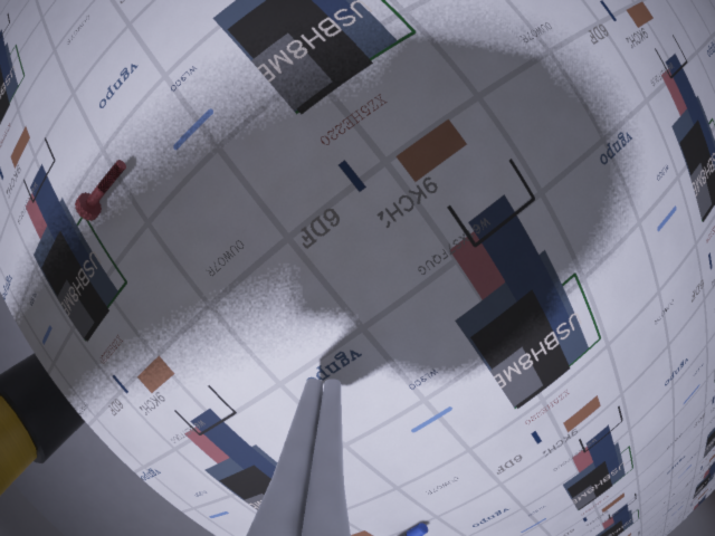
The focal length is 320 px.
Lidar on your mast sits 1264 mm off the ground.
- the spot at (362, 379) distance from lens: 138 mm.
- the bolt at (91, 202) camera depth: 111 mm.
